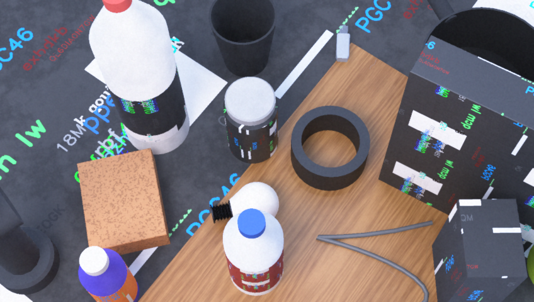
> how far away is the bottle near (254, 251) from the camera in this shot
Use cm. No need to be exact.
~86 cm
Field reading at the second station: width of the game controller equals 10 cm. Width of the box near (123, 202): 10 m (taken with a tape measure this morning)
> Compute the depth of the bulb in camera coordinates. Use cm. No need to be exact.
~99 cm
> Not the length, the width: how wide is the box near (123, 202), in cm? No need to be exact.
It looks closer to 10 cm, so I'd double-check that 10 m.
